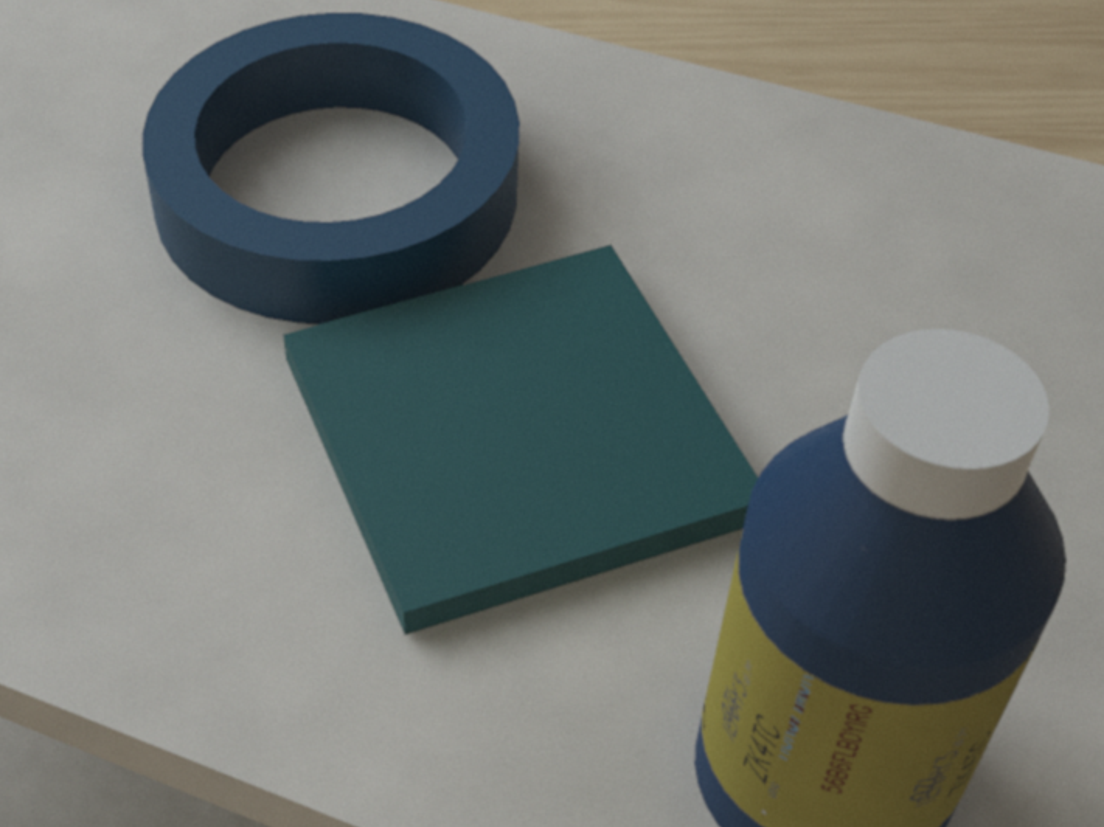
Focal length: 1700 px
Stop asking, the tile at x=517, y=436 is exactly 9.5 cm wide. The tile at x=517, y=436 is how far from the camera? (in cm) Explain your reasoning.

True size = 9.5 cm (from the question)
Edges: (340, 486), (693, 375)
Apparent size = sqrt((693 - 340)**2 + (486 - 375)**2) = 370 px
Distance from the camera = focal length * true size / apparent size = 1700 * 9.5 / 370 = 43.6 cm
